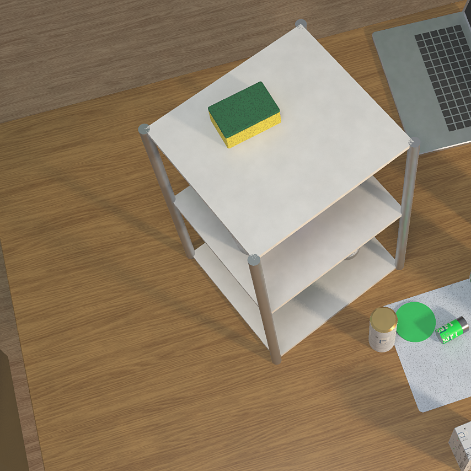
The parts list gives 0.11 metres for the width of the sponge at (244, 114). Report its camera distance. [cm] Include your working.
Physical span = 11.0 cm (from the question)
Endpoints: (216, 128), (273, 100)
Span in the image = √((273 - 216)² + (128 - 100)²) = 64 px
Focal length ≈ 1010 px
Depth = focal length · physical span / span in the image = 1010 · 11.0 / 64 = 173.6 cm
